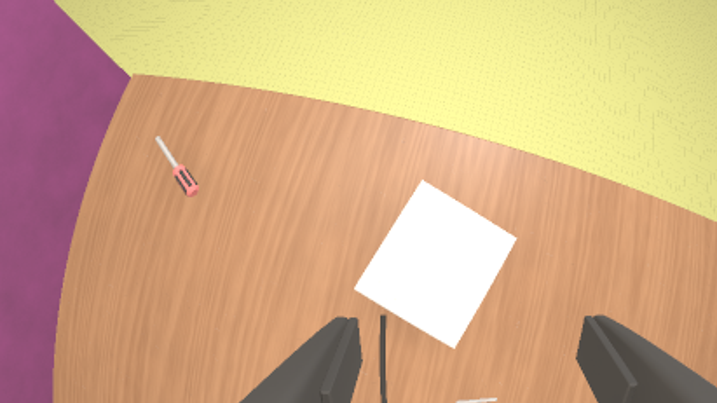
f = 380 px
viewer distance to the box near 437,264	296mm
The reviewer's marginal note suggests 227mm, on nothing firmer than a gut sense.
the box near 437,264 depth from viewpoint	296mm
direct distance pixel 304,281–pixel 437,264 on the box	153mm
